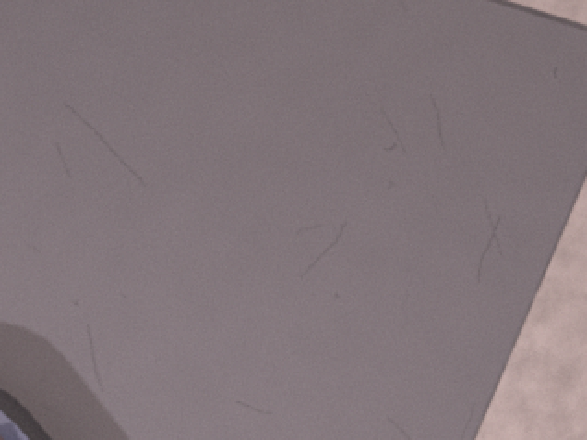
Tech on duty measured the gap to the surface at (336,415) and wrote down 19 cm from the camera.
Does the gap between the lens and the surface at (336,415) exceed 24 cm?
No
